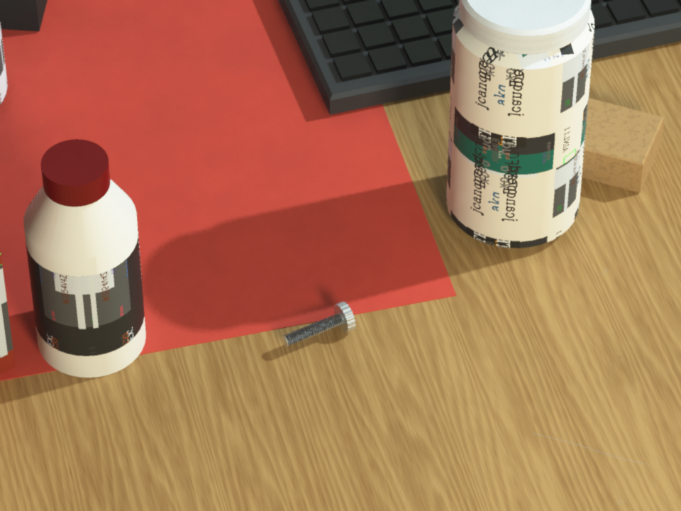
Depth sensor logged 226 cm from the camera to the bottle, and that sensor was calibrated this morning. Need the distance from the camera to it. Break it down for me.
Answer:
Distance from the camera = 226.0 cm (as stated)
So the depth is 226.0 cm.
